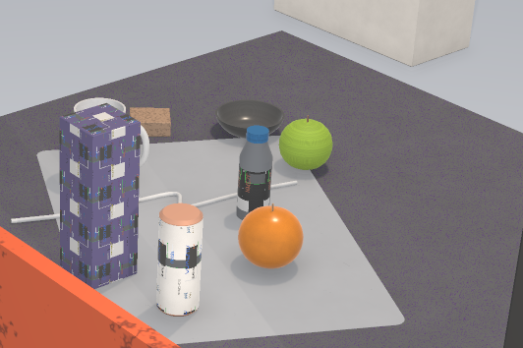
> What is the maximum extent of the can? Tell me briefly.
0.14 metres or so.
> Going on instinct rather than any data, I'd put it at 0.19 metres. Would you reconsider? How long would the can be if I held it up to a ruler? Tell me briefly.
0.14 metres or so.
